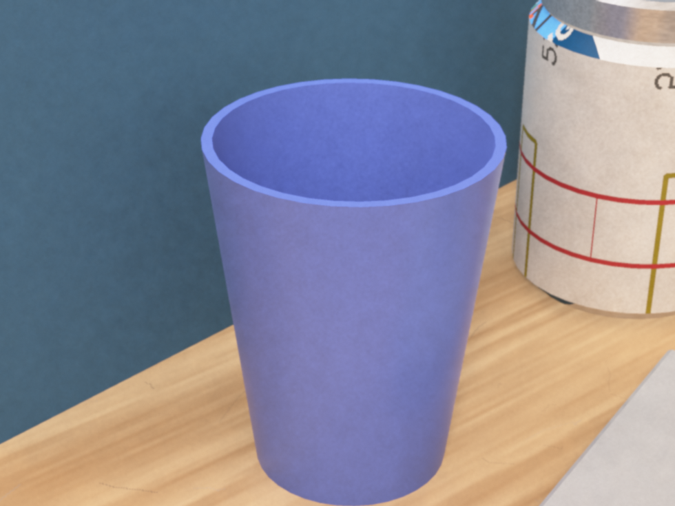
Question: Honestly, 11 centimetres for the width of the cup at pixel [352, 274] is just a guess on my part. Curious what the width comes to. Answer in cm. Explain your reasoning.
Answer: Distance from the camera ≈ 41.5 cm
Edge pixels: (231, 312), (481, 267)
Apparent size = sqrt((481 - 231)^2 + (312 - 267)^2) = 254 px
Focal length ≈ 1480 px
Actual size = distance from the camera * apparent size / focal length = 41.5 * 254 / 1480 = 7.1 cm
